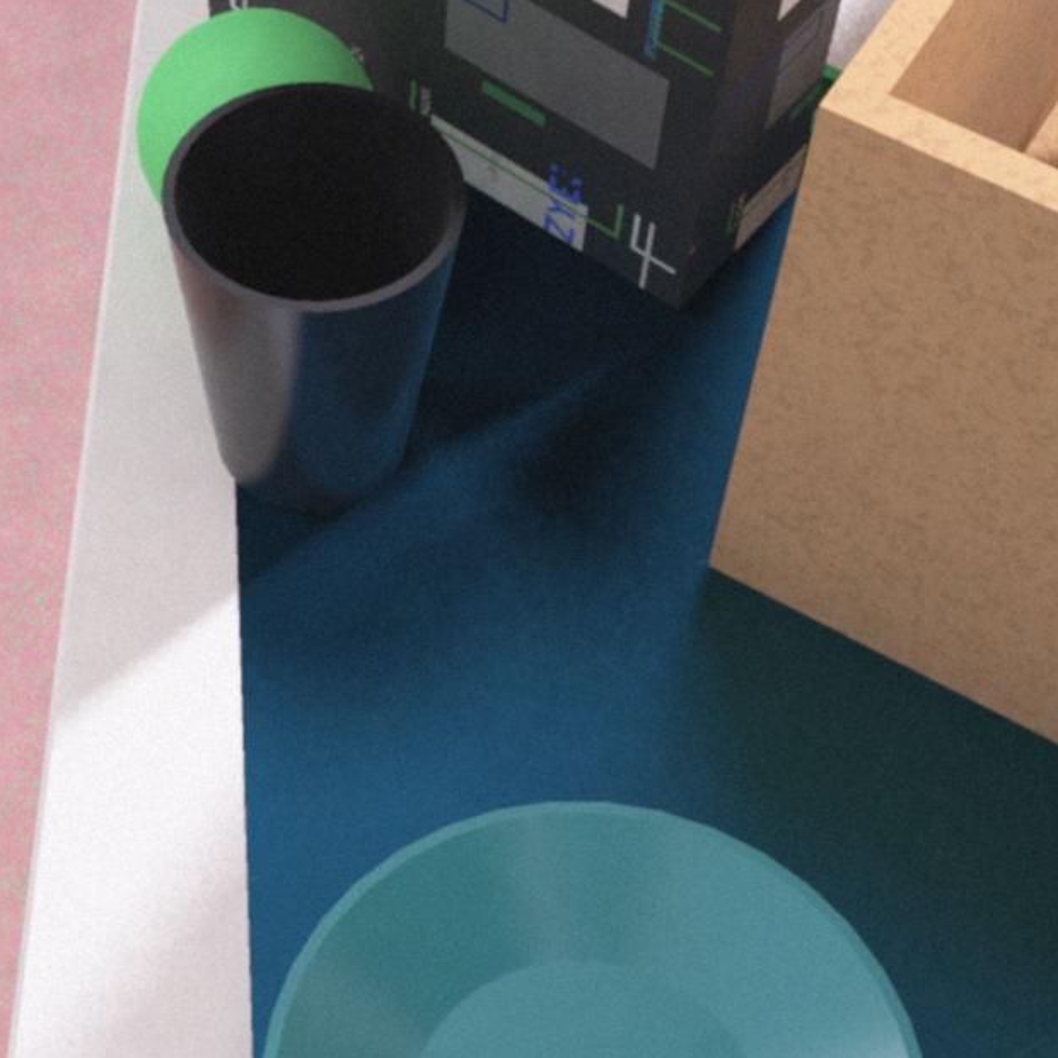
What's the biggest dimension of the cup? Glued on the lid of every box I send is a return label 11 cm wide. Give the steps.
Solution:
Distance from the camera ≈ 65.7 cm
Opposite edges: (239, 483), (342, 83)
Size in the image = √((342 - 239)² + (483 - 83)²) = 413 px
Focal length ≈ 2600 px
Physical size = distance from the camera × size in the image / focal length = 65.7 × 413 / 2600 = 10.4 cm
